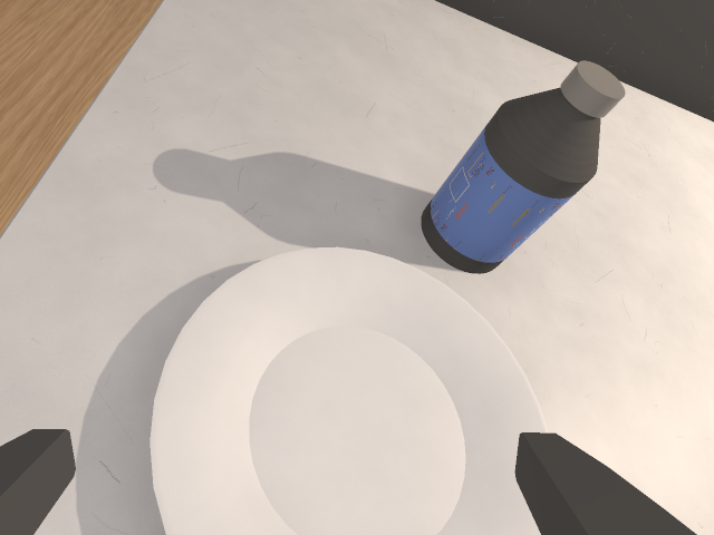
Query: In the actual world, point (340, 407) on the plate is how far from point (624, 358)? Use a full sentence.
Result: Point (340, 407) on the plate and point (624, 358) are 22.8cm apart.
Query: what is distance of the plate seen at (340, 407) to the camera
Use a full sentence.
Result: In camera coordinates, the plate seen at (340, 407) has a depth of 26.7cm.
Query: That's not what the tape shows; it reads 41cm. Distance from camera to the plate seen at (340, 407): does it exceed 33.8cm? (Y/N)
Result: Y.
